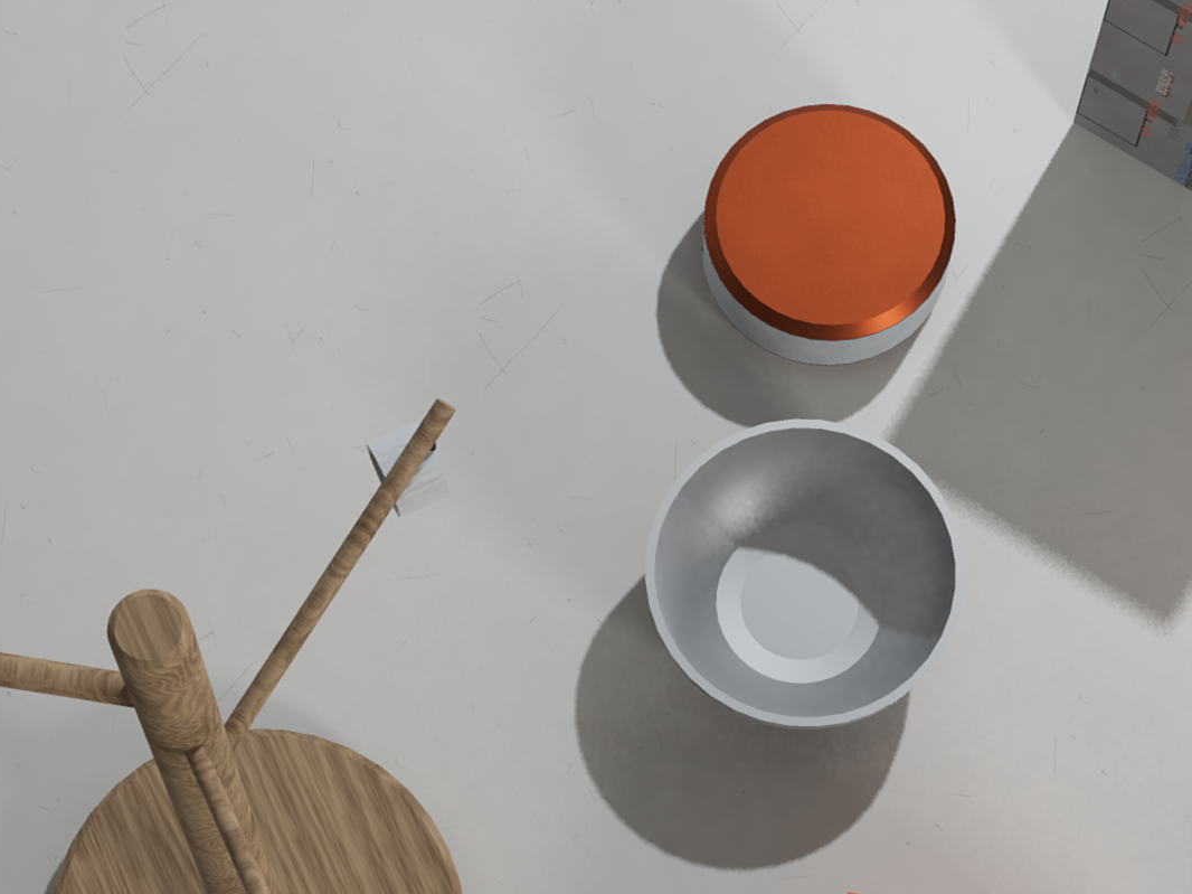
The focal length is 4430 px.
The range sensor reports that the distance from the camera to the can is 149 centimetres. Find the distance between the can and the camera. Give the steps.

Depth ≈ 149.0 cm (from the question)
No estimate is needed, so the answer is 149.0 cm.
